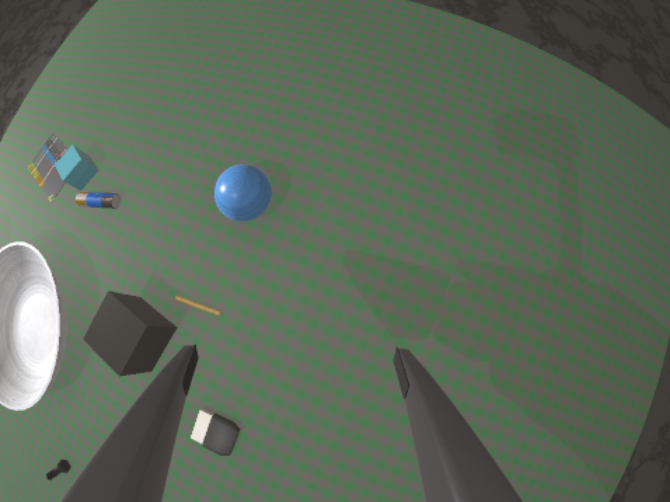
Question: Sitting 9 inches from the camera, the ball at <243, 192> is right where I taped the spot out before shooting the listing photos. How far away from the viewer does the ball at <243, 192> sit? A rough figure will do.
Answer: 9 inches

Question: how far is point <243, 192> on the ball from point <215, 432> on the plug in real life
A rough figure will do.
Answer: 7 inches

